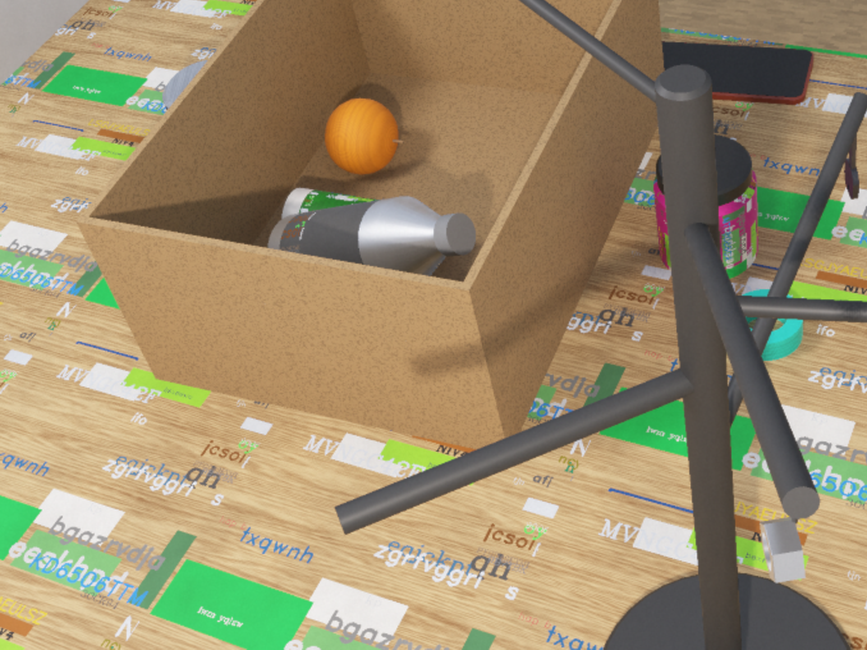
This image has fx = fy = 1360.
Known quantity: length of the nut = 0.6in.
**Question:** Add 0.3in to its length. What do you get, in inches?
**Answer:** 0.9in

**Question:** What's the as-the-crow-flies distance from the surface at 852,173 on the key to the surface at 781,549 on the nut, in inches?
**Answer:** around 13.7in

